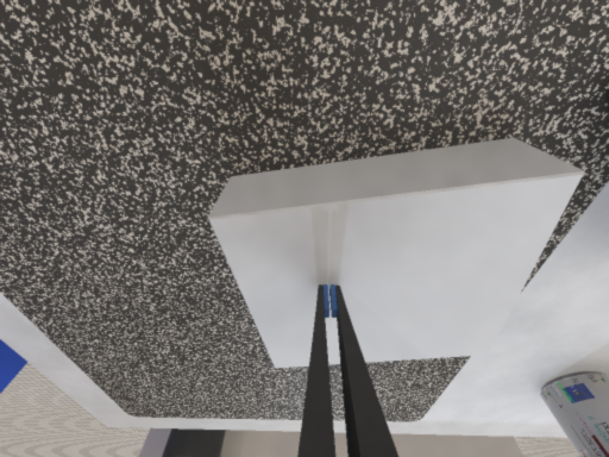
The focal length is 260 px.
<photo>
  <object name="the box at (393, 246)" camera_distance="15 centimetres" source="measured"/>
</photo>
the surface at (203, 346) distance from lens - 32 centimetres
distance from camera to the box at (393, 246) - 15 centimetres
